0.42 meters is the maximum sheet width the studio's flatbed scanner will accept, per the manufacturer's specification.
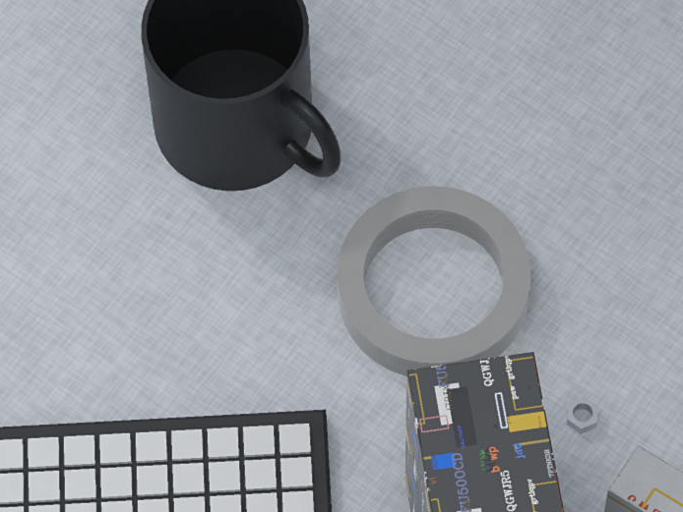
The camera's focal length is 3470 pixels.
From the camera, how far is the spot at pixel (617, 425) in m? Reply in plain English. Around 1.86 meters.
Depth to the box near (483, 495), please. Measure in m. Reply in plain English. About 1.68 meters.
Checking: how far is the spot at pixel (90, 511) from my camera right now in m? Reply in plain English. Looks like 1.82 meters.
